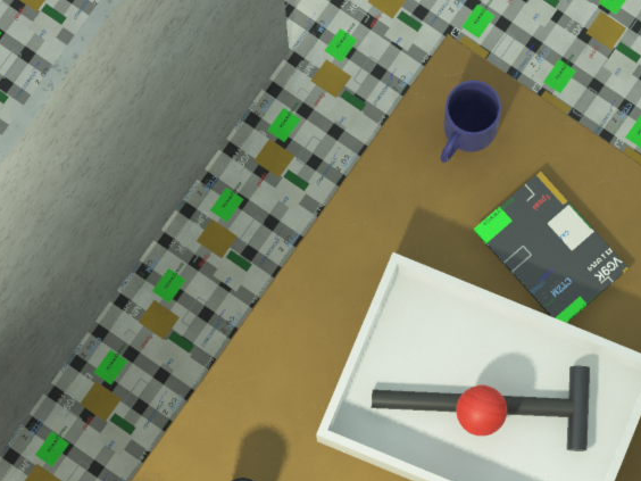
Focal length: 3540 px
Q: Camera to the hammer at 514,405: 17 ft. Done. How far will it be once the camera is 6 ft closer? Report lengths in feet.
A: That comes to 11 ft.
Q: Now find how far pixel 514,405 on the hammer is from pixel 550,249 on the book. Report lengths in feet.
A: Measured in 3D, the distance from pixel 550,249 on the book to pixel 514,405 on the hammer is 0.8 ft.
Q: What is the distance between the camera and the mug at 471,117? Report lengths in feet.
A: Measured from the camera, the mug at 471,117 is 17.3 ft away.
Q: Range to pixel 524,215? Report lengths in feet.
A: Pixel 524,215 sits 17.2 ft from the camera.
